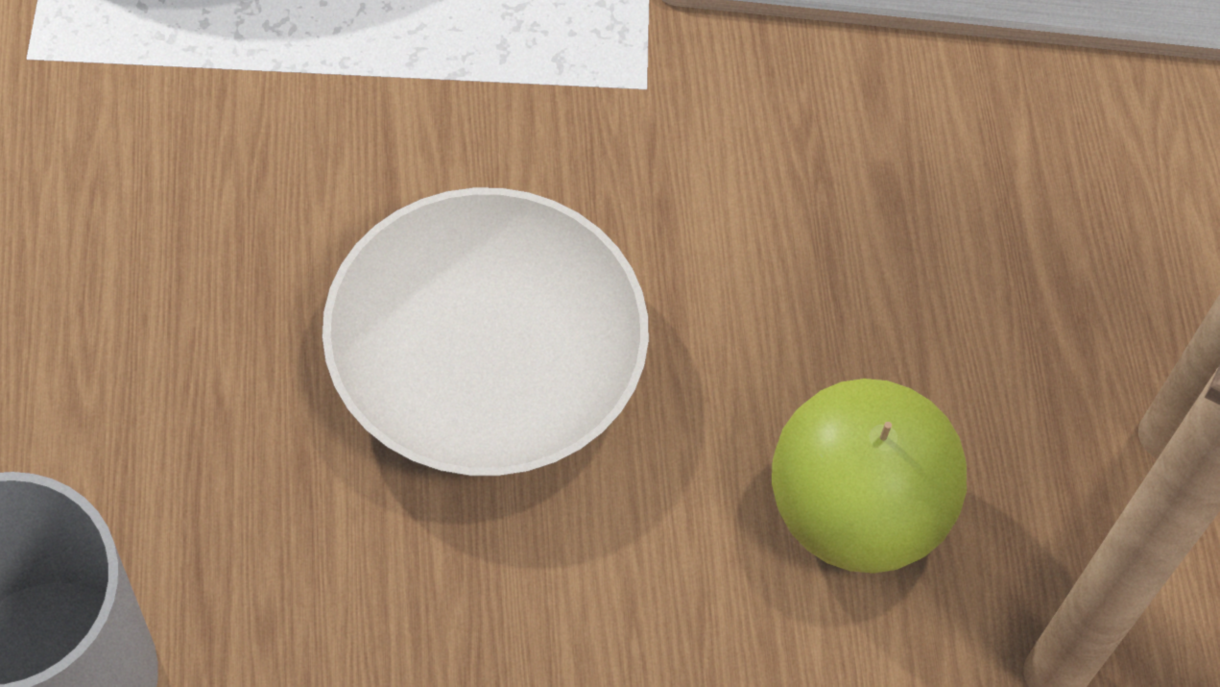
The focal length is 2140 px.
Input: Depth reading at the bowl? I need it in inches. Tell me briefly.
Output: The camera is 32.7 in from the bowl.
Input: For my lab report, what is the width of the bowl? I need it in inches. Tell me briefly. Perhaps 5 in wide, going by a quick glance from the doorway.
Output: It's about 4.8 in across.
